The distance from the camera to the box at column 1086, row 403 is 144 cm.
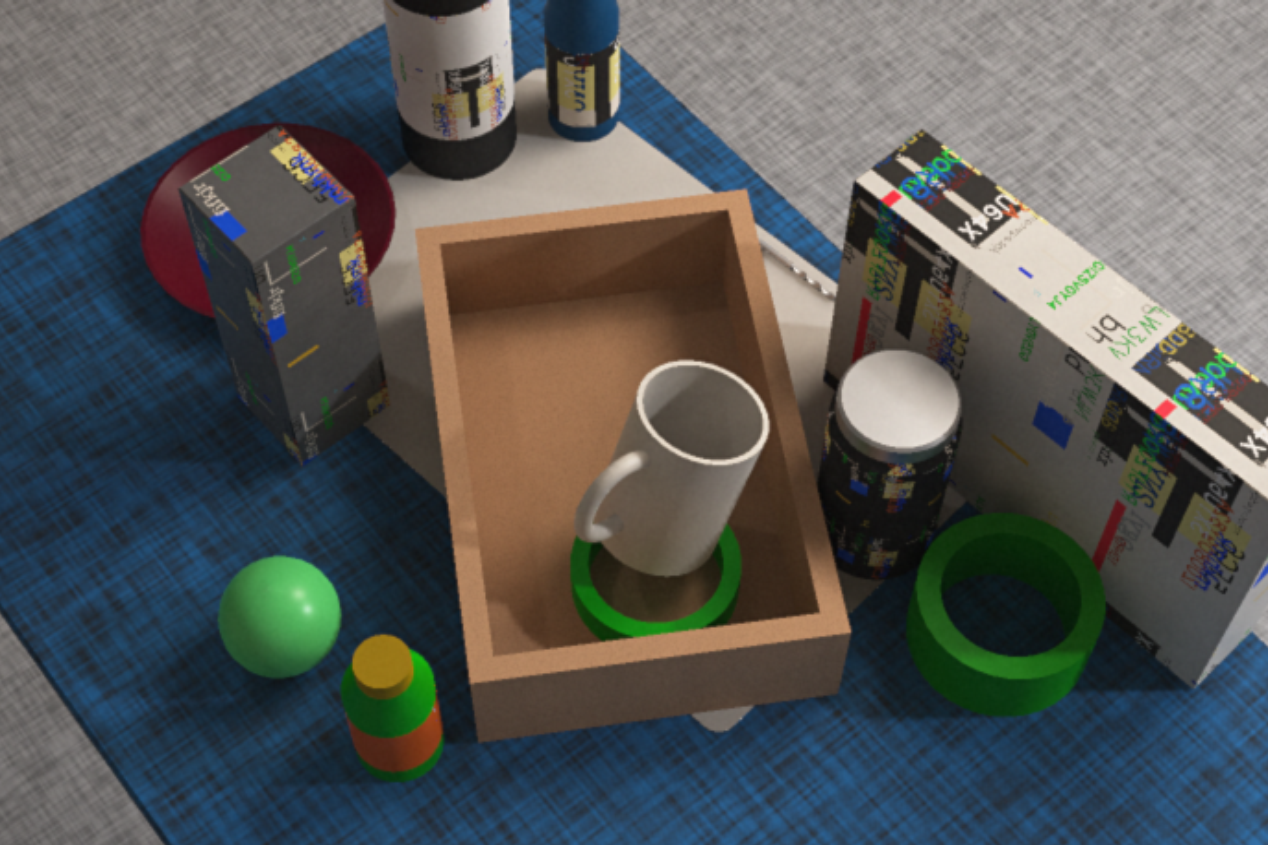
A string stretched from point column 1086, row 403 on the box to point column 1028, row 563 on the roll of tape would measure 20 cm.
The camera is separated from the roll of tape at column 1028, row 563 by 159 cm.
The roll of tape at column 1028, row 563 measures 14 cm across.
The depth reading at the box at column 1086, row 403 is 144 cm.
